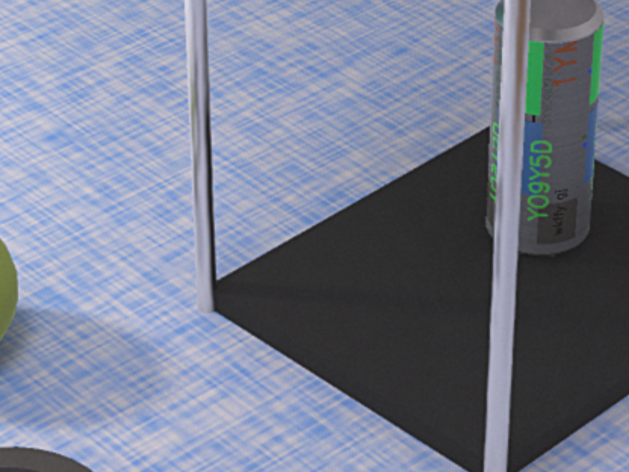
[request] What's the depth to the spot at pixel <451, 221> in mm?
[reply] Roughly 1271 millimeters.
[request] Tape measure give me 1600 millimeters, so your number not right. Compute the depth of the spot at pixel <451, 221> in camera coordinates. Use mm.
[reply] It's 1600 millimeters away.
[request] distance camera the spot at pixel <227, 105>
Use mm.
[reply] 1748 millimeters from the camera.
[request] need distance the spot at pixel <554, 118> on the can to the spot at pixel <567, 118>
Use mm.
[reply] 9 millimeters
